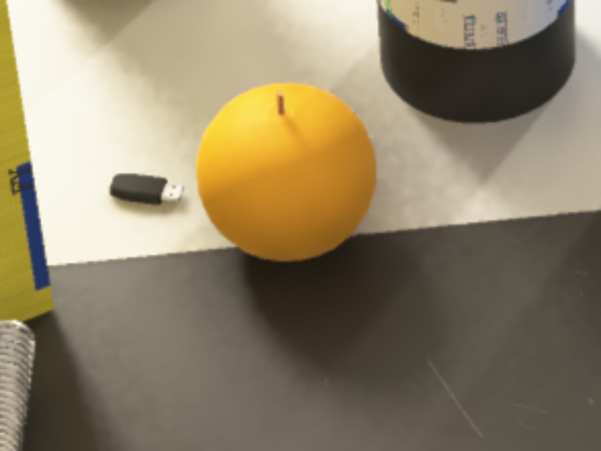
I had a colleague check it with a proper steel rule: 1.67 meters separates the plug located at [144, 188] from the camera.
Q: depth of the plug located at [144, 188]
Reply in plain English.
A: According to the information above, 1.67 meters.
